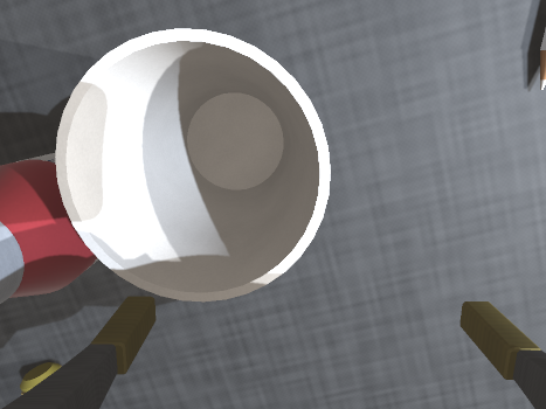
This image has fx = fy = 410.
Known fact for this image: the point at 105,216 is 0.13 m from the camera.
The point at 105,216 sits 0.13 m from the camera.
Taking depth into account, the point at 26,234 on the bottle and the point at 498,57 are 0.21 m apart.
